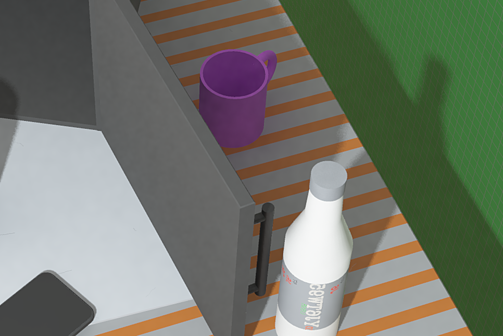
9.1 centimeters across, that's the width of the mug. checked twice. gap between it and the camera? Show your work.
True size ≈ 9.1 cm (from the question)
Opposite edges: (199, 97), (265, 99)
Size in the image = √((265 − 199)² + (99 − 97)²) = 66 px
Focal length ≈ 1320 px
Depth = focal length × true size / size in the image = 1320 × 9.1 / 66 = 182.0 cm
